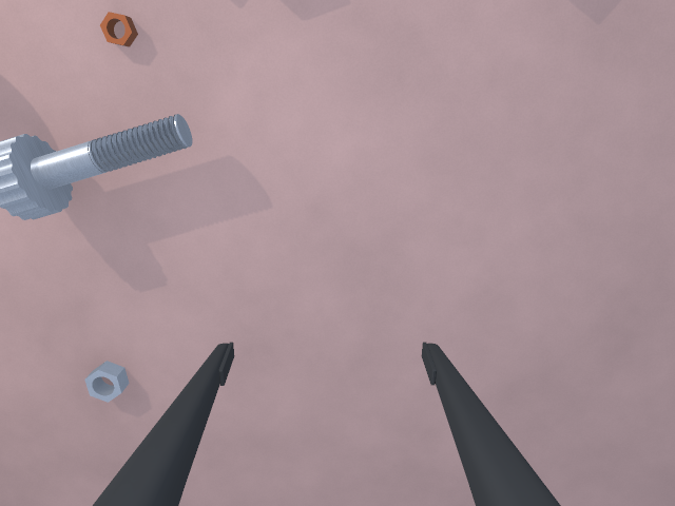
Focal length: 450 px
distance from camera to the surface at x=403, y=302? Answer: ~255 millimetres.
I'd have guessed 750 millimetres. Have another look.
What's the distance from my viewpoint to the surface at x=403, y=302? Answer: ~255 millimetres.
